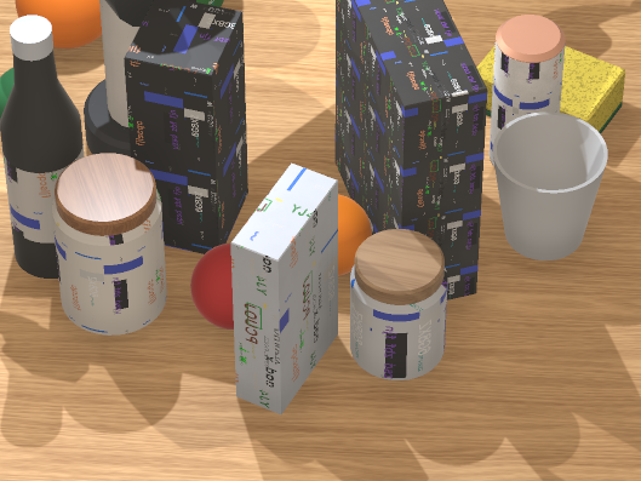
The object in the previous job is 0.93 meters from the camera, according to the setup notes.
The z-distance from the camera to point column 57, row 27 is 2.33 meters.
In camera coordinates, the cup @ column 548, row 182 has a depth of 2.23 meters.
